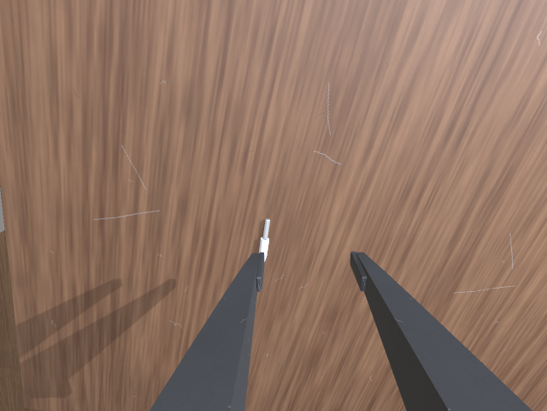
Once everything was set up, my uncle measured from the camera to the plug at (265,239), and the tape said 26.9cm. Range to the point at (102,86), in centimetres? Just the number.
22.7
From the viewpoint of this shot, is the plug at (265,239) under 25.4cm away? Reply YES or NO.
NO
